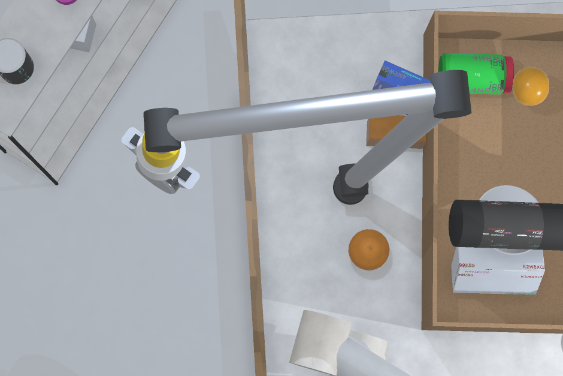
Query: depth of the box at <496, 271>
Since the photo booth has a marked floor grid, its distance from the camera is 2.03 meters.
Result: 2.03 meters
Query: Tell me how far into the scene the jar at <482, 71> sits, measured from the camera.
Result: 2.1 meters
